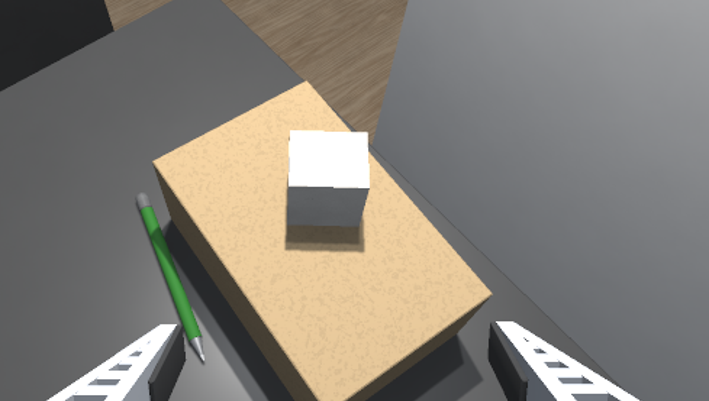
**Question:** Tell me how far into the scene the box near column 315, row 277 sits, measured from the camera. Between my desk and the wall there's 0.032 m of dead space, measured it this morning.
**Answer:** 0.341 m

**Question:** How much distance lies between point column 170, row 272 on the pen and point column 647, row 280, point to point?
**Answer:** 0.659 m

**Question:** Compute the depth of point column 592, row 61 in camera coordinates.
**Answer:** 0.701 m

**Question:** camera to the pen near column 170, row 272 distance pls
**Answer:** 0.403 m

